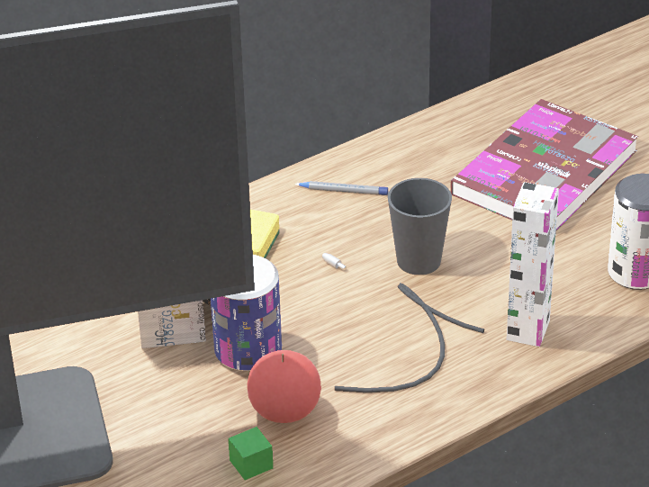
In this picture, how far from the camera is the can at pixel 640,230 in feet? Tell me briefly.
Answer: Close to 7.2 ft.
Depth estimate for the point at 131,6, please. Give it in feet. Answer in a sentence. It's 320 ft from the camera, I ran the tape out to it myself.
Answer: 320 ft can't be right. It looks like about 14.1 ft.
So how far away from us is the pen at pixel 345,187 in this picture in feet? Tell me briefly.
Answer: 7.9 ft.
